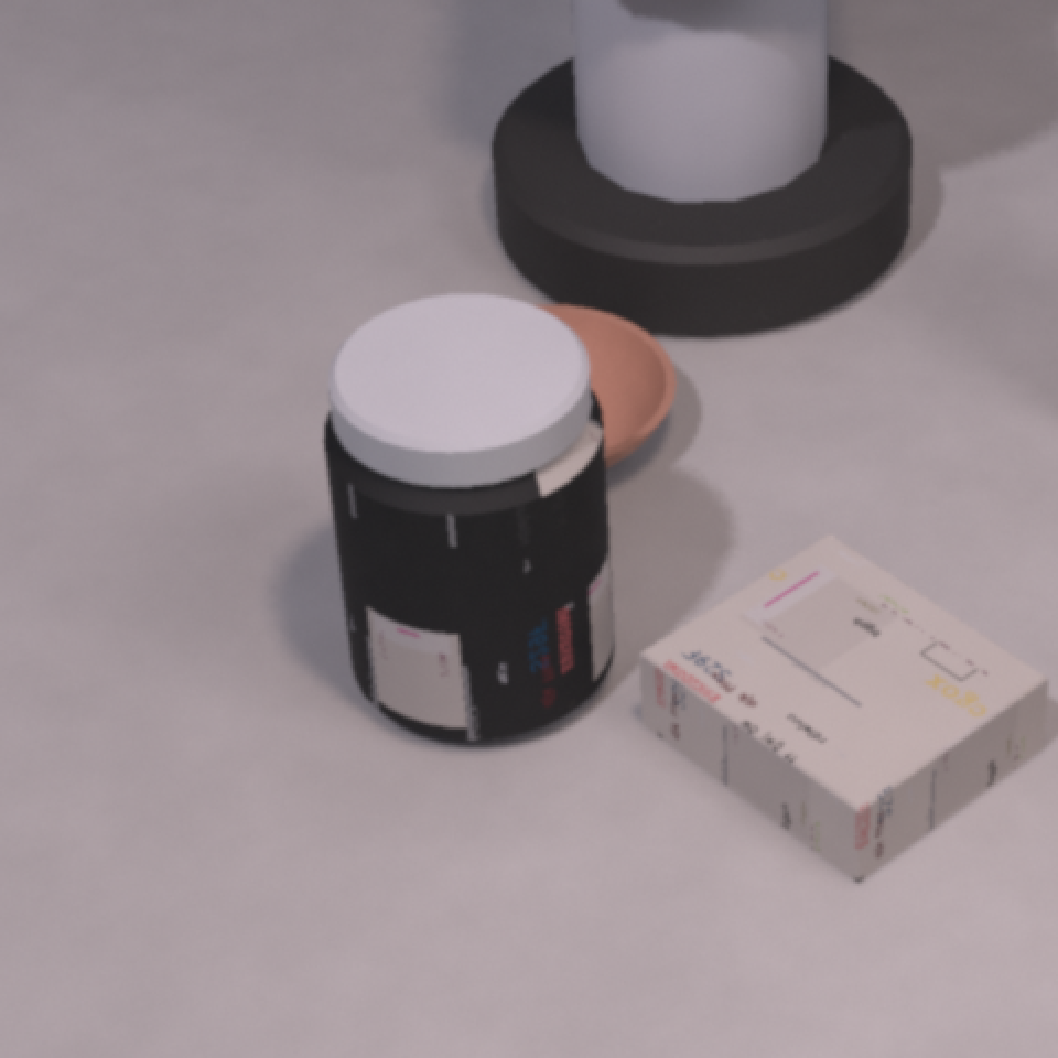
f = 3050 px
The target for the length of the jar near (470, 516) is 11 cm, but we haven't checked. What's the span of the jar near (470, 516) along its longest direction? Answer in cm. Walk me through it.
Depth ≈ 81.1 cm
Endpoints: (455, 296), (482, 738)
Span in pixels = sqrt((482 - 455)^2 + (738 - 296)^2) = 443 px
Real span = depth * span in pixels / focal length = 81.1 * 443 / 3050 = 11.8 cm
